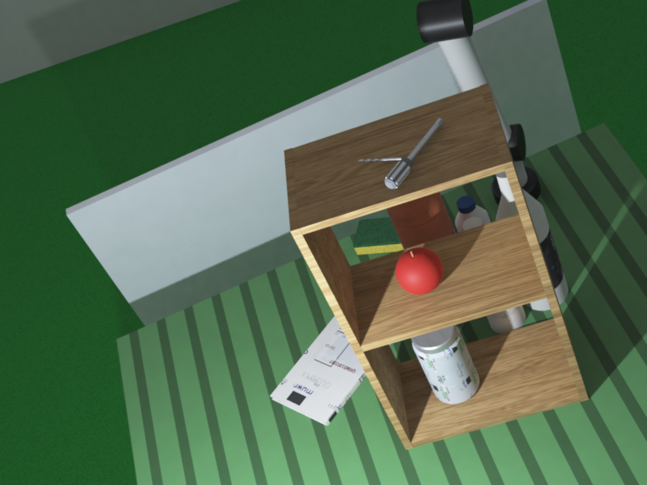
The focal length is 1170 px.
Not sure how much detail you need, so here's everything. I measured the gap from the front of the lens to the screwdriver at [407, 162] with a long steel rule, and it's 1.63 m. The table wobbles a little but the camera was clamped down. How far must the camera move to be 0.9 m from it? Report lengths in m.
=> 0.73 m
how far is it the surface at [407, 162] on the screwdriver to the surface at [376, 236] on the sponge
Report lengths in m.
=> 0.74 m
